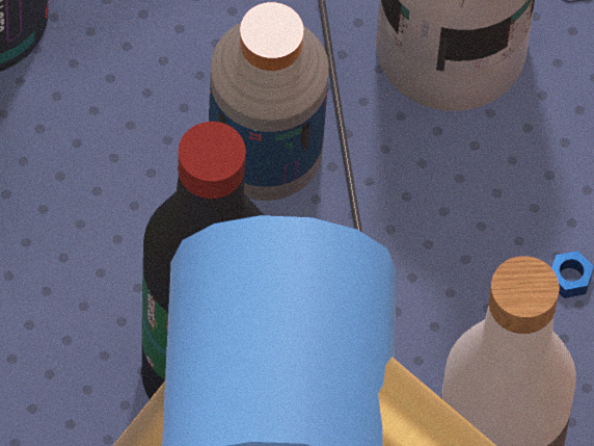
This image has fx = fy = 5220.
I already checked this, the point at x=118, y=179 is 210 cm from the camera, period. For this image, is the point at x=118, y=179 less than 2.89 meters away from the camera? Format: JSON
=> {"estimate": true}
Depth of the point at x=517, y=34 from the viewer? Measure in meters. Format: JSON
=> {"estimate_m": 2.08}
